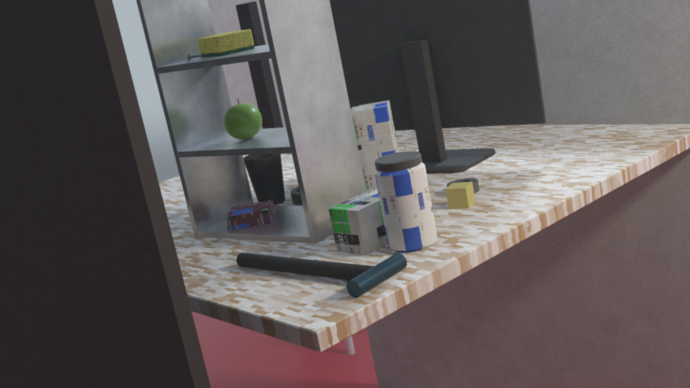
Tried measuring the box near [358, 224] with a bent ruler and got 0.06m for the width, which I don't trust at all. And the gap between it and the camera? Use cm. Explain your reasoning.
True size: about 8.5 cm
Edge pixels: (332, 228), (383, 218)
Size in the image = sqrt((383 - 332)^2 + (228 - 218)^2) = 52 px
Focal length: about 840 px
Distance = focal length * true size / size in the image = 840 * 8.5 / 52 = 137.3 cm
